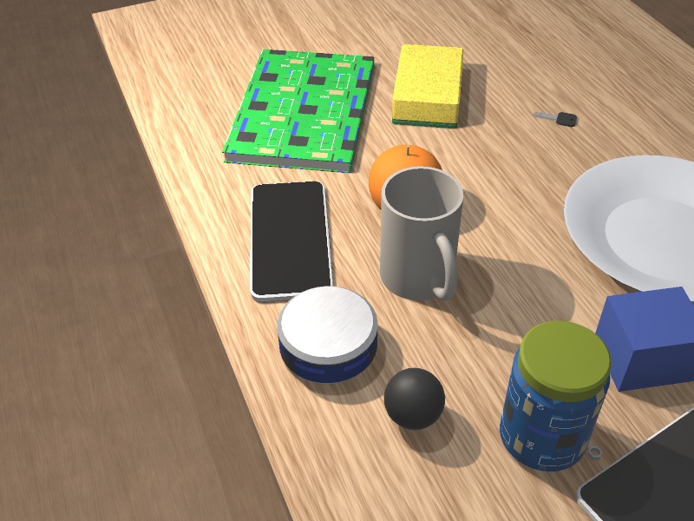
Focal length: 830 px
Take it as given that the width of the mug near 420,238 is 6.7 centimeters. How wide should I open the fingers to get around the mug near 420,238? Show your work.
Real size = 6.7 cm, as given
No estimate is needed, so the answer is 6.7 cm.
